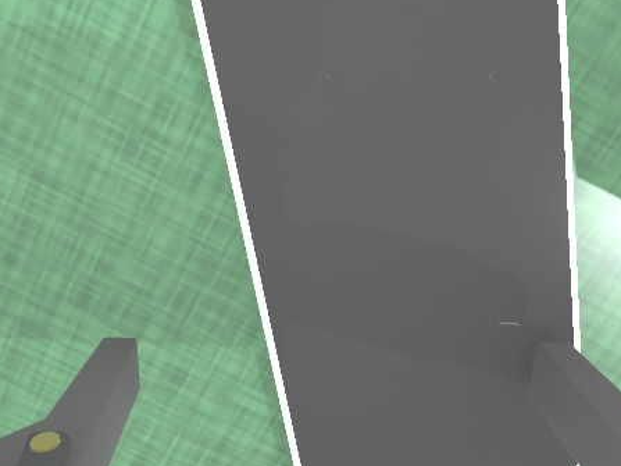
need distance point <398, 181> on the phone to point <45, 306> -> Close to 9.2 centimetres.
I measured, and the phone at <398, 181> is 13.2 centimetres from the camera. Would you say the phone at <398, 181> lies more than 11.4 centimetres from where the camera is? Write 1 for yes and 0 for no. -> 1
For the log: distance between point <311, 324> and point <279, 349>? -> I get 1 centimetre.
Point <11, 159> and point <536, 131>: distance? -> I get 11.6 centimetres.
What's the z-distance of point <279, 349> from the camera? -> It's 14.4 centimetres away.
